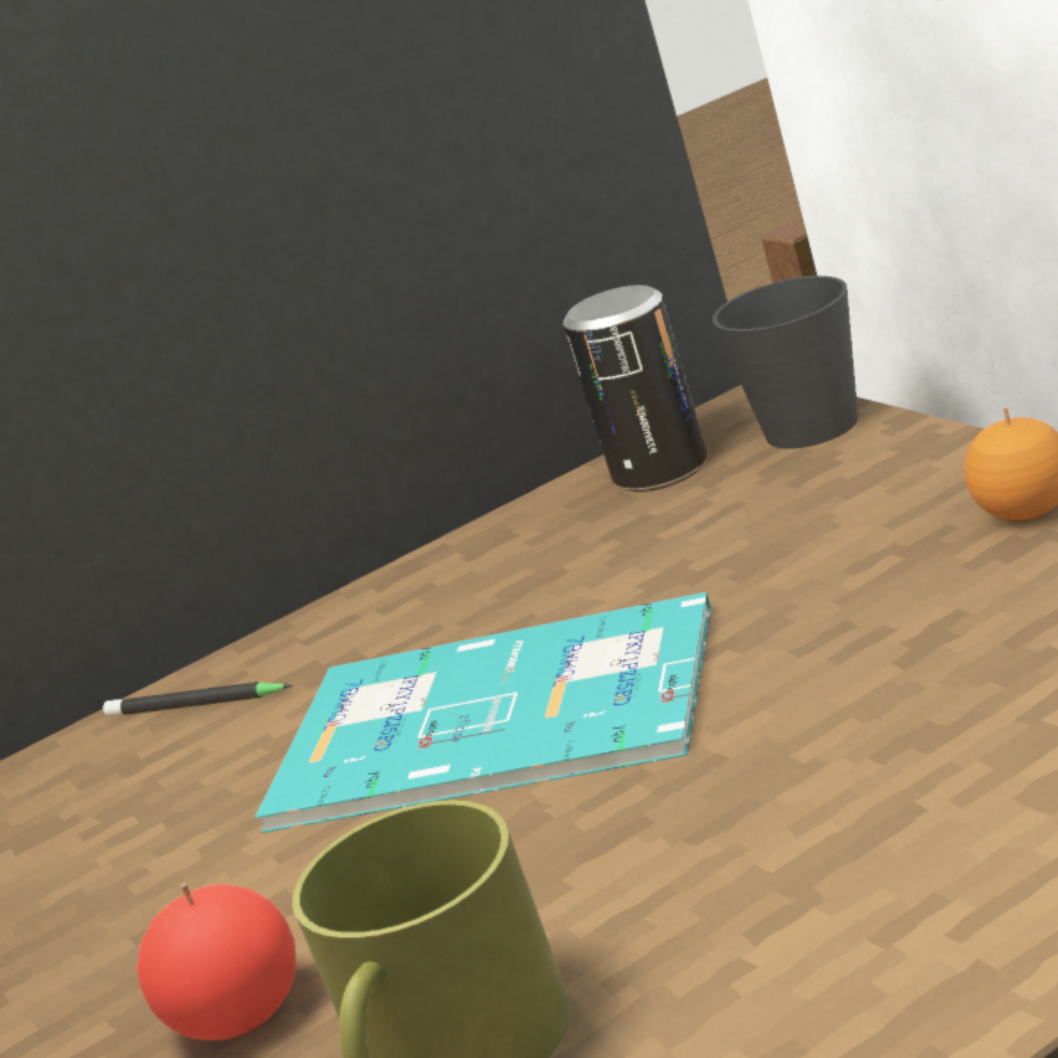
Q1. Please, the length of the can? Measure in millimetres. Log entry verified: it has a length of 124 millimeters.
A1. 124

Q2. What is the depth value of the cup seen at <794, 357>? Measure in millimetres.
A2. 1200

